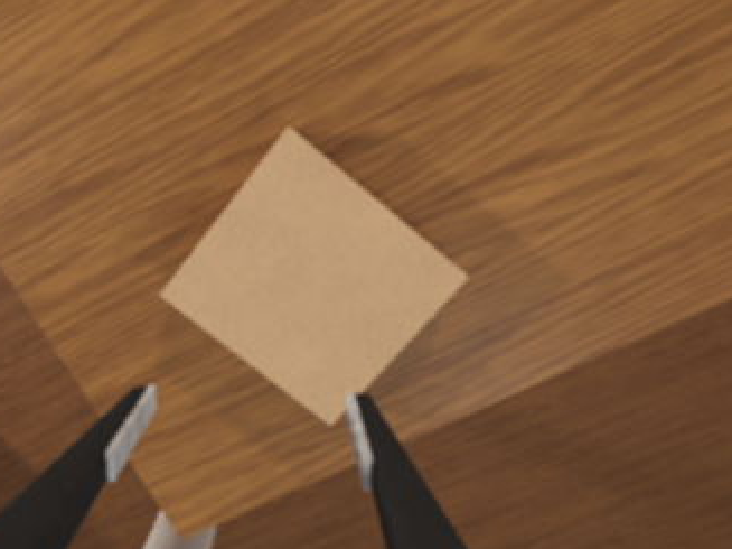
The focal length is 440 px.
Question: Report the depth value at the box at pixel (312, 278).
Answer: Close to 38.1 cm.

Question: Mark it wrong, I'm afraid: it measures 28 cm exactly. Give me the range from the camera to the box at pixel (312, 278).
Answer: I'll go with the given 28 cm.

